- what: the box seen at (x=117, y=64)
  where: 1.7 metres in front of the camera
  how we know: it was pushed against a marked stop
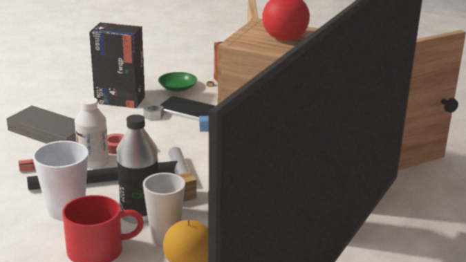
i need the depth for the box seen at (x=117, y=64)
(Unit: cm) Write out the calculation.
Depth = 170.0 cm (your figure)
So the depth is 170.0 cm.
